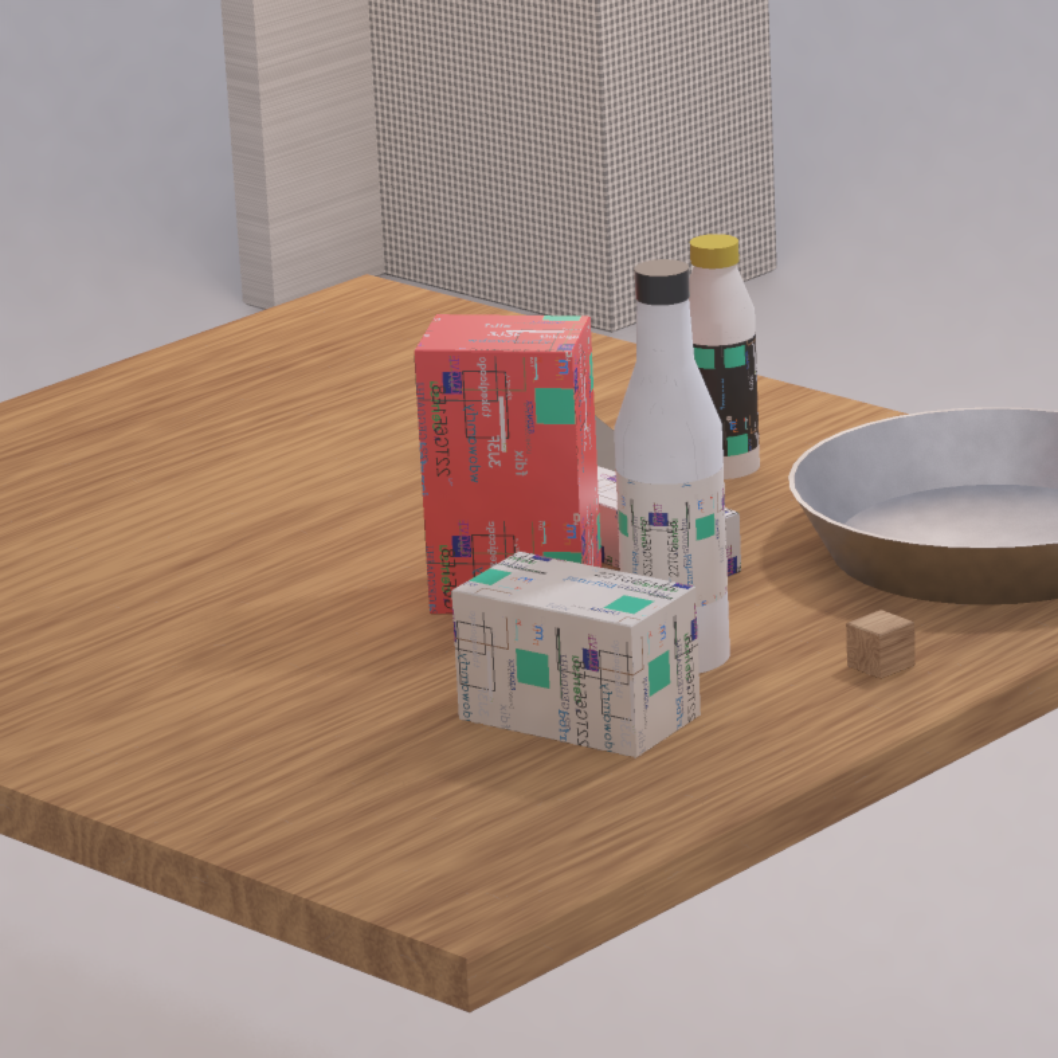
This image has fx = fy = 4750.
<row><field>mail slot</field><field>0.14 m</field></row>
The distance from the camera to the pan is 2.9 m.
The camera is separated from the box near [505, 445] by 2.72 m.
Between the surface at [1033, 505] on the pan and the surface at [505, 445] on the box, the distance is 0.36 m.
